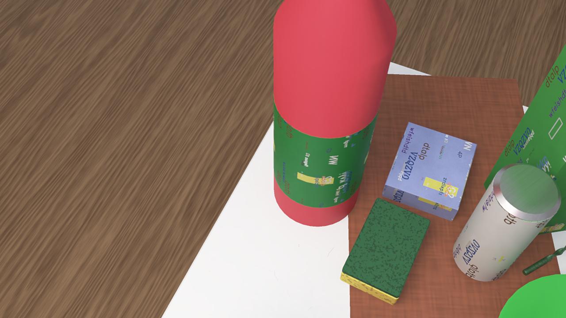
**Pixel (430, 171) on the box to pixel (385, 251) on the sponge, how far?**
10.3 centimetres or so.

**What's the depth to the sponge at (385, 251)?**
About 55.2 centimetres.

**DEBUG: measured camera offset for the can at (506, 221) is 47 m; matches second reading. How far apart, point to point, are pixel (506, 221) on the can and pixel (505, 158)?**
That's roughly 11.7 centimetres.

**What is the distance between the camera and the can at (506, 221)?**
I think there's been a mix-up: it looks like 46.7 centimetres, not 47 m.

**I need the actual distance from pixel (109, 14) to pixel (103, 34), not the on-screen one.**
Close to 8.8 centimetres.

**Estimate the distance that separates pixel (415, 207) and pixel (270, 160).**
Just about 15.9 centimetres.

